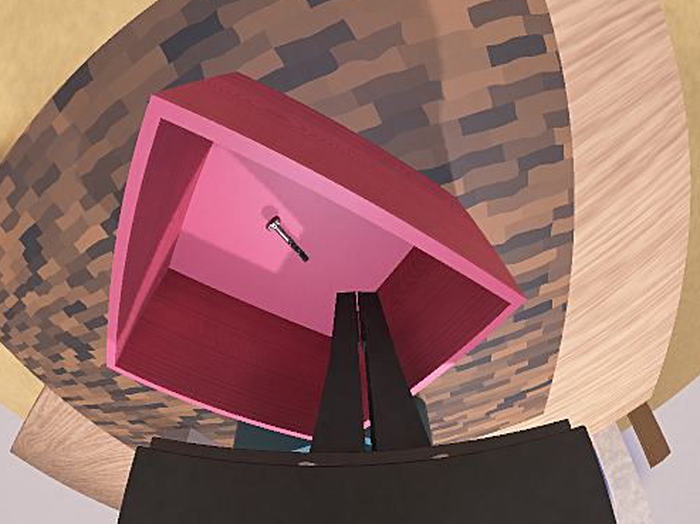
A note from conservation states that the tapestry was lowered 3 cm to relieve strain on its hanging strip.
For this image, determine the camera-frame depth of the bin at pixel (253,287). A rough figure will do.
roughly 16 cm
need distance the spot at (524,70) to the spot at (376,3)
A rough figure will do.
roughly 7 cm
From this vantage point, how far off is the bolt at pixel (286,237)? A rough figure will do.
roughly 14 cm
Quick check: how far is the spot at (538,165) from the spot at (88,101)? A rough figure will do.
roughly 21 cm
